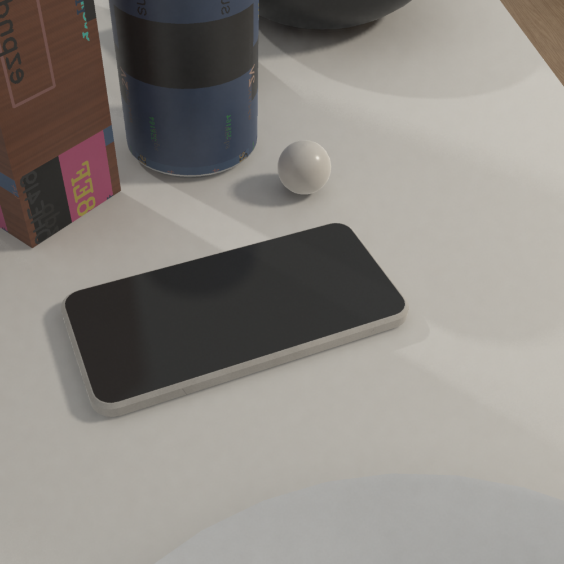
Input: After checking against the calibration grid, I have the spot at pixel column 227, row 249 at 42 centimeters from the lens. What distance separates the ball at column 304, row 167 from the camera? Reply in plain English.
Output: The depth is 43.4 centimeters.
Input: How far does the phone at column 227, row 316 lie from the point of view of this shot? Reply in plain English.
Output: The depth is 37.2 centimeters.
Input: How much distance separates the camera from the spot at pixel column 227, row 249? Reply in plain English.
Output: 42 centimeters from the camera.
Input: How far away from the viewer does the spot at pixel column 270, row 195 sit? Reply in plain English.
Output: That's 45.5 centimeters.
